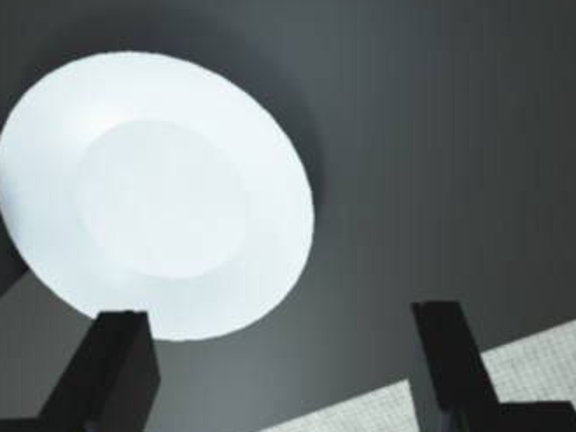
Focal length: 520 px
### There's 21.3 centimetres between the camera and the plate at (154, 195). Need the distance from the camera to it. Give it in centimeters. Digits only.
21.3

